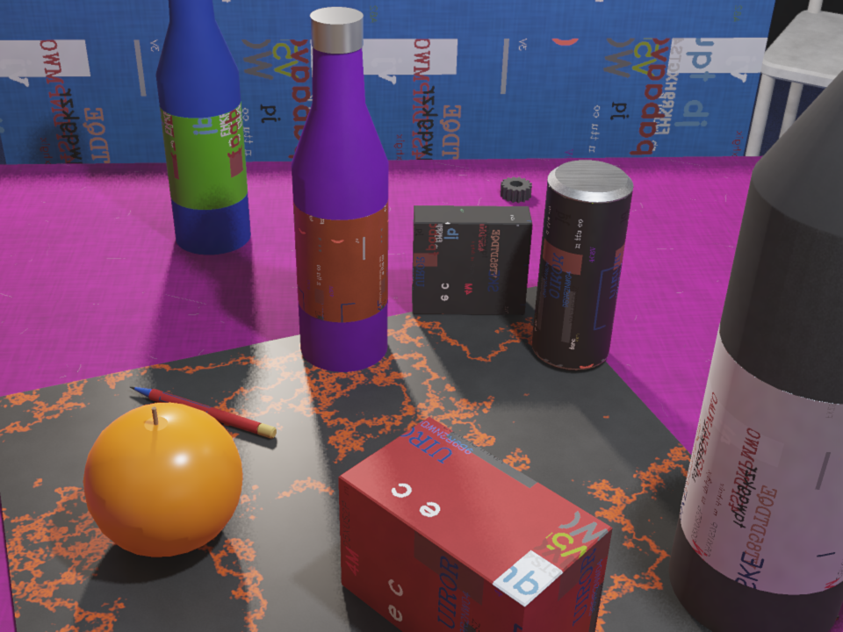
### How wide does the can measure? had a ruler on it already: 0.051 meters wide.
0.051 meters, as you mentioned.

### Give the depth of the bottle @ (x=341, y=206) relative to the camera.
The depth is 0.641 meters.

